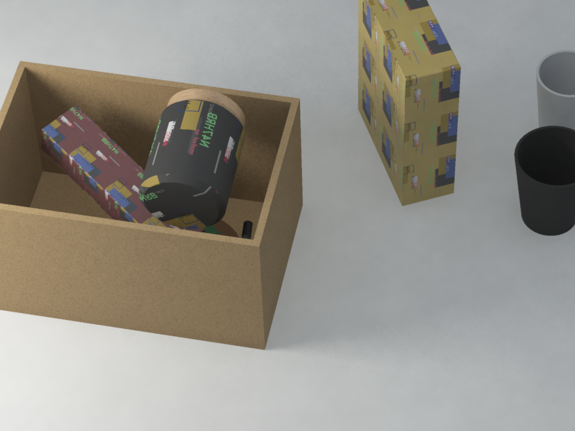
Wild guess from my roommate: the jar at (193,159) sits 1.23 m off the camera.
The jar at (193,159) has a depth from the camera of 2.08 m.
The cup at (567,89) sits 2.33 m from the camera.
